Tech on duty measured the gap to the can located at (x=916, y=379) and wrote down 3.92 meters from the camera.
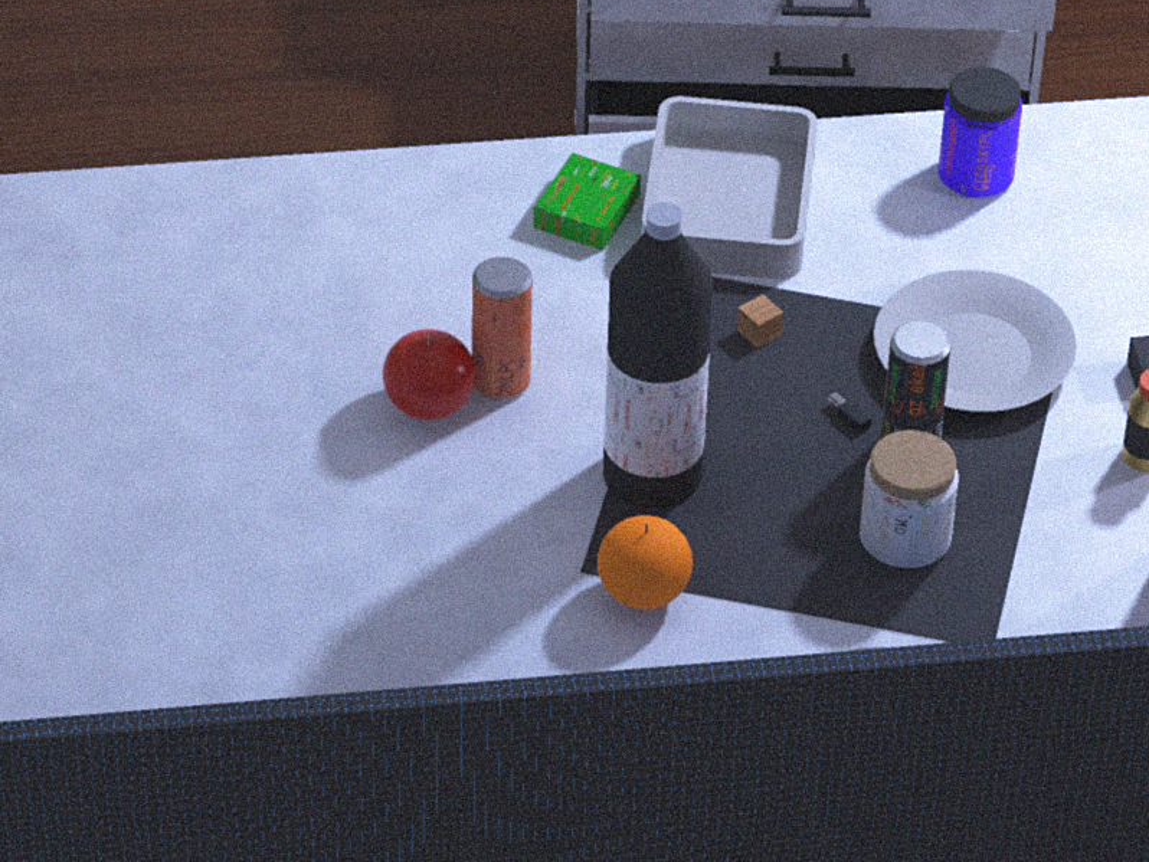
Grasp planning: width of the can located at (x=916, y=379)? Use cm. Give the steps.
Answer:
Depth ≈ 392.0 cm (from the question)
Endpoints: (887, 378), (946, 384)
Span in the image = sqrt((946 - 887)^2 + (384 - 378)^2) = 59 px
Focal length ≈ 4500 px
Physical span = depth * span in the image / focal length = 392.0 * 59 / 4500 = 5.1 cm
